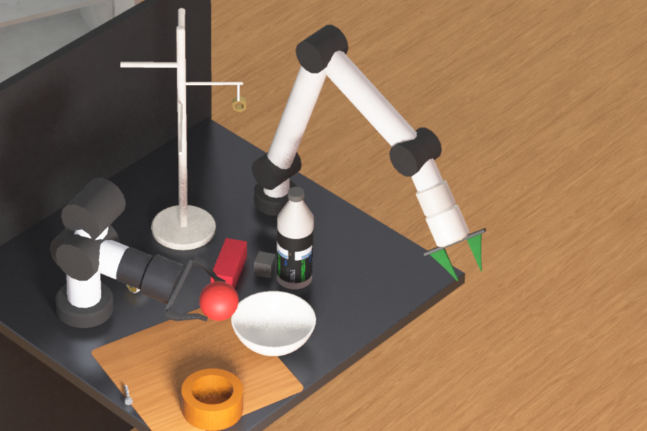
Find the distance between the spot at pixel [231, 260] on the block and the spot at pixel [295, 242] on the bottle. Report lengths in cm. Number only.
15
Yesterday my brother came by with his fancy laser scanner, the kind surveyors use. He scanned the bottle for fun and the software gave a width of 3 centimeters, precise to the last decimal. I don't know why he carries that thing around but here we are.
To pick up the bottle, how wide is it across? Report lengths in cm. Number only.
3
